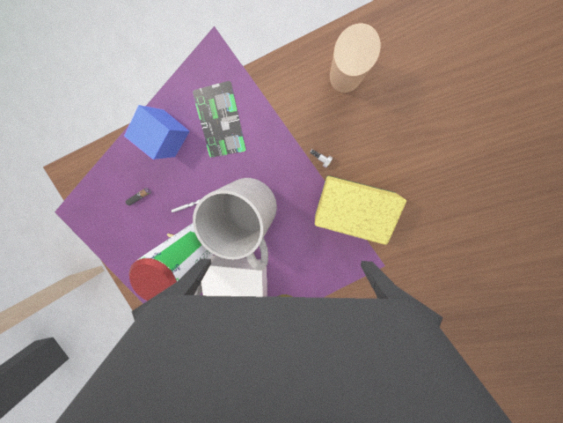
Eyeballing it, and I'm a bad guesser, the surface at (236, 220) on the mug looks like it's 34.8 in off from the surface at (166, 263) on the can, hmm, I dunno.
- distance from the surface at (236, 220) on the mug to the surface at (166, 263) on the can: 5 in.
